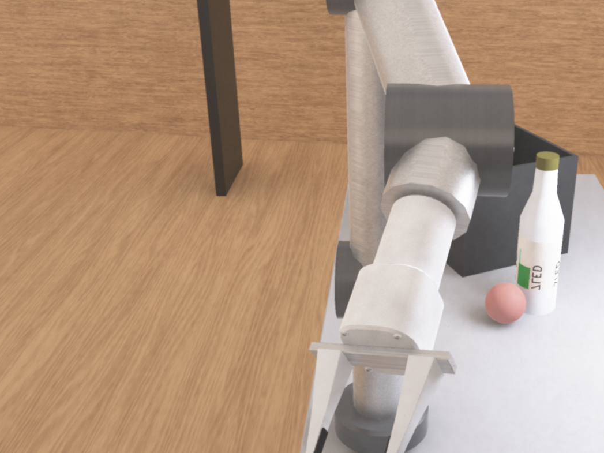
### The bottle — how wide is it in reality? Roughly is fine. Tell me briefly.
Probably around 2 in.

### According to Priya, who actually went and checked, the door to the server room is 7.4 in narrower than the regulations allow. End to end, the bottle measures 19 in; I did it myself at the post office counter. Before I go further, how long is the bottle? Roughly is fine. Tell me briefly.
19 in.

